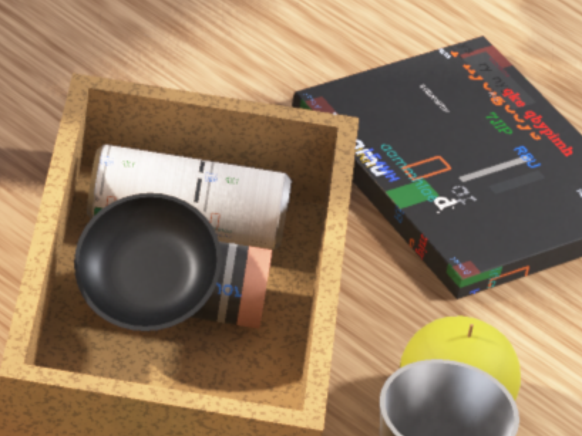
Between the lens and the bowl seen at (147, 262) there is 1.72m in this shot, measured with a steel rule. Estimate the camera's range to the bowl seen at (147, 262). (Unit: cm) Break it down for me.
Distance ≈ 172.0 cm (from the question)
Answer: 172.0 cm
